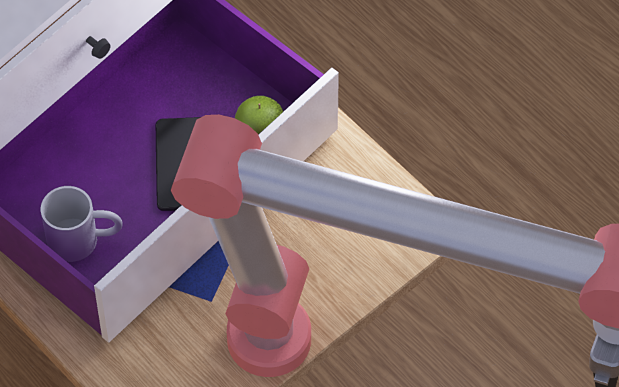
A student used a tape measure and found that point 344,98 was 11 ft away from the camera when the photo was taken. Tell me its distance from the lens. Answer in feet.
11 ft
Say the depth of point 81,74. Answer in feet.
roughly 8.5 ft
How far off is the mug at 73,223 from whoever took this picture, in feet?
roughly 8.7 ft
